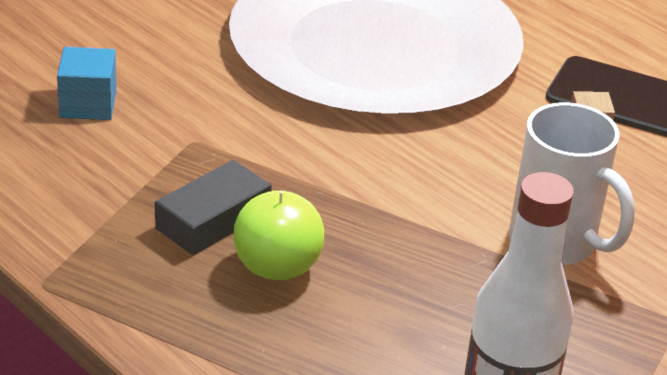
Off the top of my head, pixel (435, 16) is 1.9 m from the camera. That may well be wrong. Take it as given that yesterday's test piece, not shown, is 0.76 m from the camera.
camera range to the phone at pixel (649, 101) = 1.4 m
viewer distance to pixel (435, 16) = 1.5 m
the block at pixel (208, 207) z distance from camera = 1.21 m
